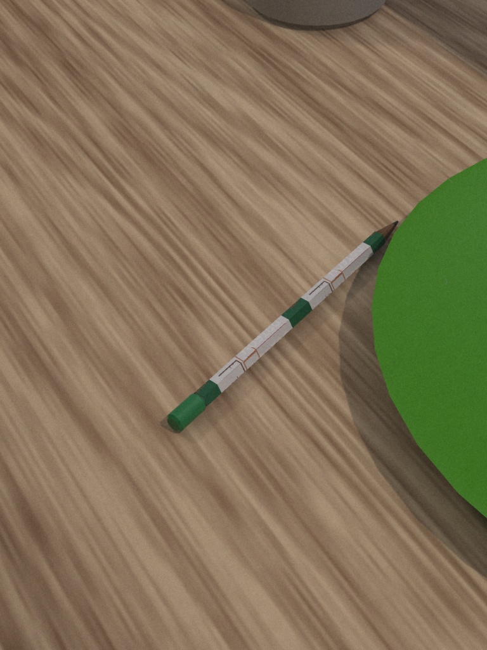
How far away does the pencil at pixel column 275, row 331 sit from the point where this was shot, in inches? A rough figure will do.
15
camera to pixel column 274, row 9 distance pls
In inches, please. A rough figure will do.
21
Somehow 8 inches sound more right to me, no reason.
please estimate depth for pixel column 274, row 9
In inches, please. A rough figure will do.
21
